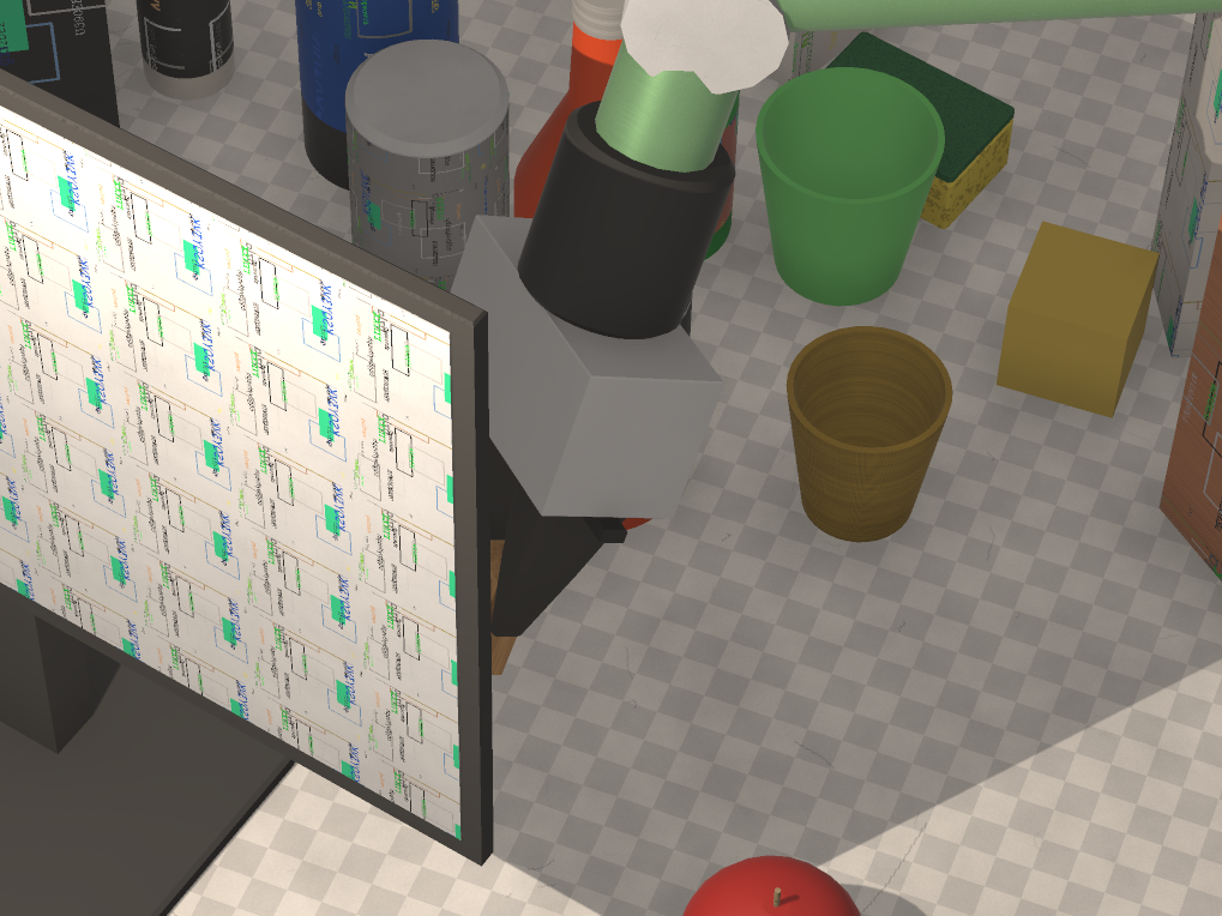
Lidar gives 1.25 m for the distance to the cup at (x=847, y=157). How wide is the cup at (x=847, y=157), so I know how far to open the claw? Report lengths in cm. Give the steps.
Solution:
Depth = 125.0 cm (from the question)
Edge pixels: (758, 154), (921, 213)
Apparent span = √((921 - 758)² + (213 - 154)²) = 173 px
Focal length ≈ 3750 px
Real span = depth · apparent span / focal length = 125.0 · 173 / 3750 = 5.8 cm
